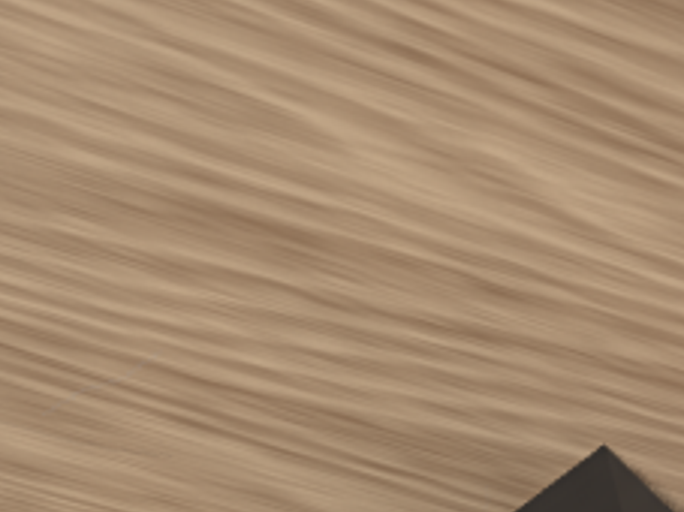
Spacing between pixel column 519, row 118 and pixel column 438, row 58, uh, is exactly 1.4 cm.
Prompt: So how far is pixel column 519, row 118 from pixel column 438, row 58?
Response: 1.4 cm.

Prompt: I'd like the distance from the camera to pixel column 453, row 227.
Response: 14 cm.

